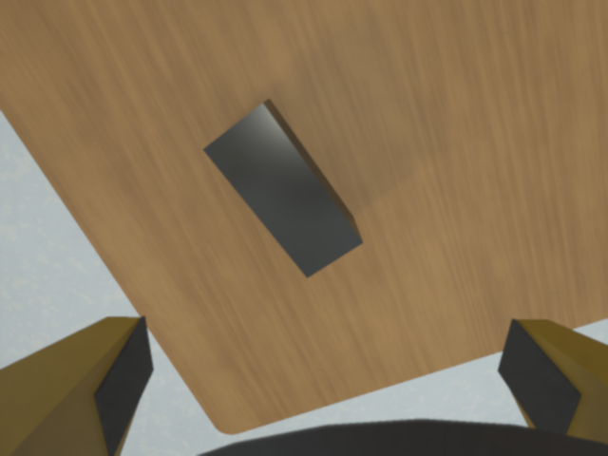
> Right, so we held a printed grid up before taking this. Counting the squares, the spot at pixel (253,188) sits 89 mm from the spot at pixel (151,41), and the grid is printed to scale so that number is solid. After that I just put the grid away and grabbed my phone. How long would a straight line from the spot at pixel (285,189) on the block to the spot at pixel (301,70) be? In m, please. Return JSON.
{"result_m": 0.063}
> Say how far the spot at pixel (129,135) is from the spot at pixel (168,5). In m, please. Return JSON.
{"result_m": 0.066}
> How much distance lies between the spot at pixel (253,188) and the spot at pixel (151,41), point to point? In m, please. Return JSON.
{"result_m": 0.089}
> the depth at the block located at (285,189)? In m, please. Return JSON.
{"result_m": 0.176}
